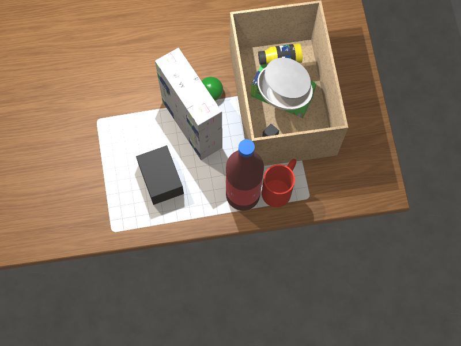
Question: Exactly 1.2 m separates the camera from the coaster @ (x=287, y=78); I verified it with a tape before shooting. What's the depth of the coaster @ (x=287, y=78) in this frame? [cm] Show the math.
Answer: Distance from the camera ≈ 120.0 cm, as given
Answer: 120.0 cm
